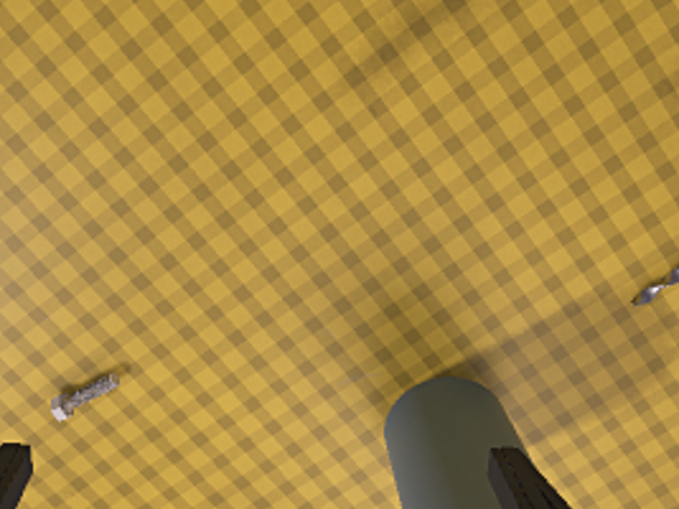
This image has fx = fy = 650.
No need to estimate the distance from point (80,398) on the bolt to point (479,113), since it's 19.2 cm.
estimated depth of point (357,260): 25.8 cm.
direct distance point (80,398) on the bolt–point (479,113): 19.2 cm.
